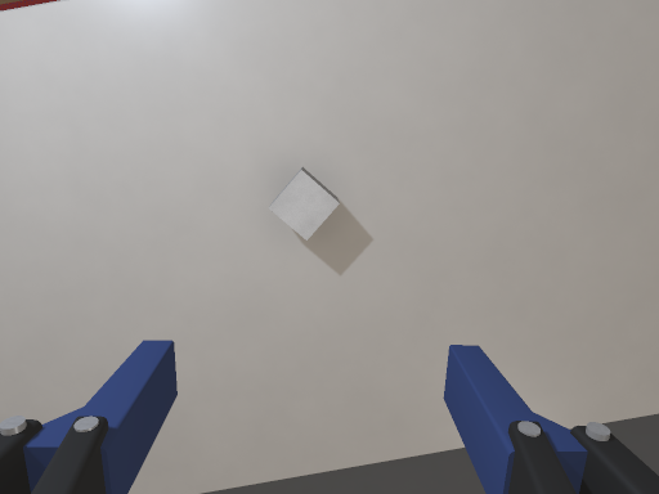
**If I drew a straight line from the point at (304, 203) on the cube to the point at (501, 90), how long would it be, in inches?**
8.5 inches

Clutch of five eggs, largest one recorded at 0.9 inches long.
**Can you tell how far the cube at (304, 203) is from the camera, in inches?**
16.5 inches

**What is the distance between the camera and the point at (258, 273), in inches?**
18.8 inches

